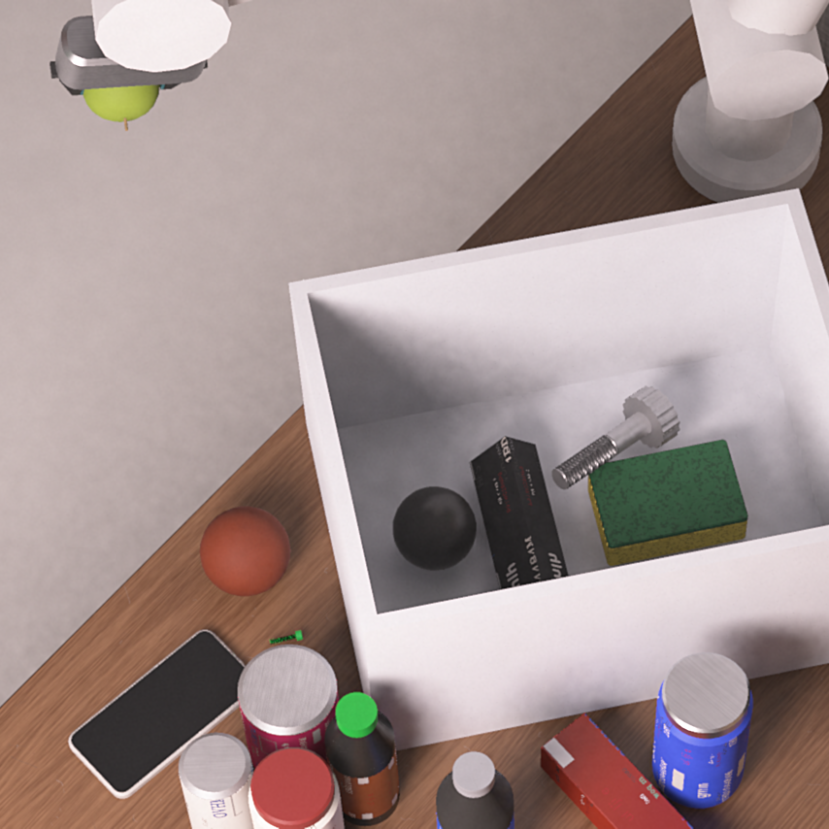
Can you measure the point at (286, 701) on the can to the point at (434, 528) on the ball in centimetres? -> approximately 20 centimeters
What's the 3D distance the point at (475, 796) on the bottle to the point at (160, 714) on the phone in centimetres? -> approximately 32 centimeters
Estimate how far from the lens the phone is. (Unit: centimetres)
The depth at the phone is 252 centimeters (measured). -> 252 centimeters
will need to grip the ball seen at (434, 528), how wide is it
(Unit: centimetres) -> approximately 7 centimeters
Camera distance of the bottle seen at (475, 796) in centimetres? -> approximately 232 centimeters
